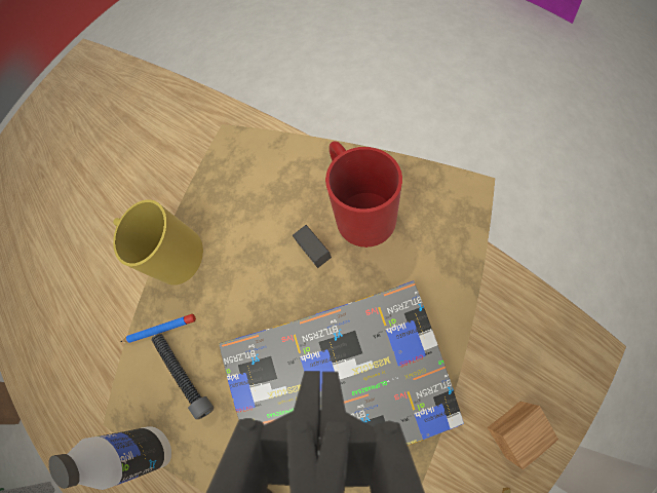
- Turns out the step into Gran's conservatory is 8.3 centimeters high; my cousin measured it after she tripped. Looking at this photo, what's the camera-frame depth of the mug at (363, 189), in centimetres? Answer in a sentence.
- Along the camera's viewing axis, the mug at (363, 189) is 35.2 centimeters out.
